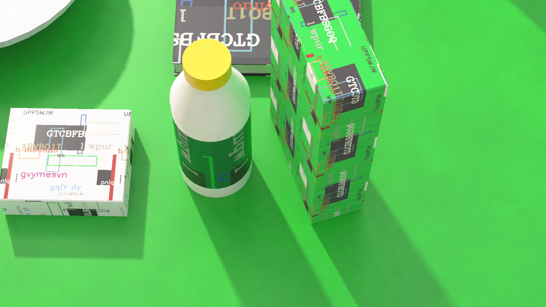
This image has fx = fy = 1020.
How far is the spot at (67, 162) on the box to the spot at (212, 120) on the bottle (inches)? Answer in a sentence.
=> The spot at (67, 162) on the box and the spot at (212, 120) on the bottle are 5.3 inches apart.
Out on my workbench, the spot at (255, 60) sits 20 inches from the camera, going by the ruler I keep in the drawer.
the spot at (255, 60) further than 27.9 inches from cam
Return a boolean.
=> False
